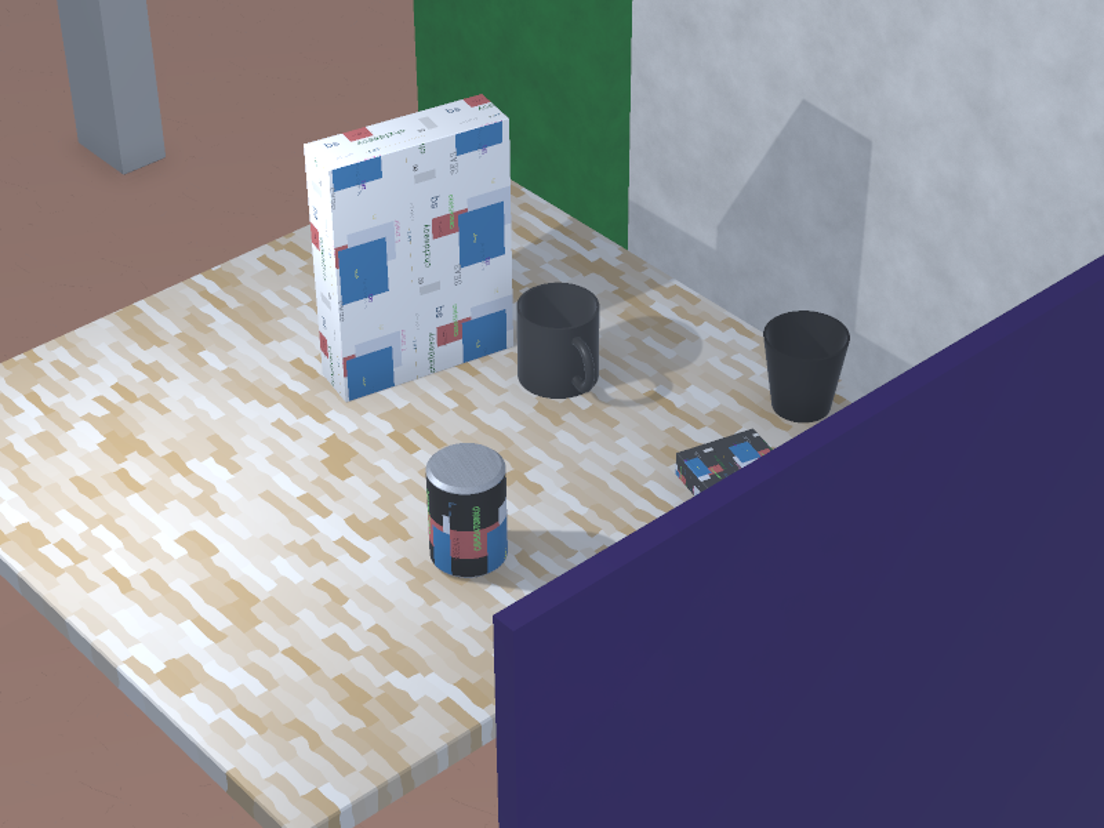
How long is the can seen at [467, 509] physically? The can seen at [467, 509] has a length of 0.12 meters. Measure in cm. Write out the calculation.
Physical size = 12.0 cm (from the question)
Answer: 12.0 cm
